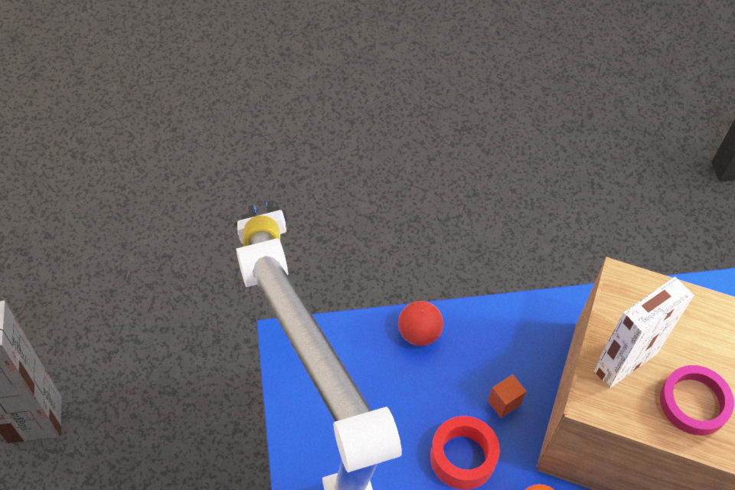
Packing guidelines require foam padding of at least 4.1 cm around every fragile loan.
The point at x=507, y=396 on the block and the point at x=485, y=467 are 13 cm apart.
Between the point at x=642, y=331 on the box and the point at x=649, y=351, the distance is 14 cm.
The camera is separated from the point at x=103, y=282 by 273 cm.
